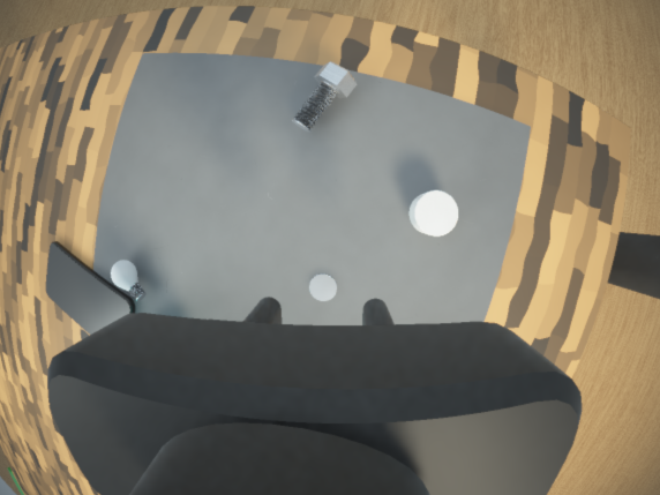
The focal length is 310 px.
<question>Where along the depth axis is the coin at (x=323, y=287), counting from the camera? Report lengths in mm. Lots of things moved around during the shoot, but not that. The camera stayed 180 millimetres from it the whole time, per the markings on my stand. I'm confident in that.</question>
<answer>180 millimetres, as you mentioned.</answer>
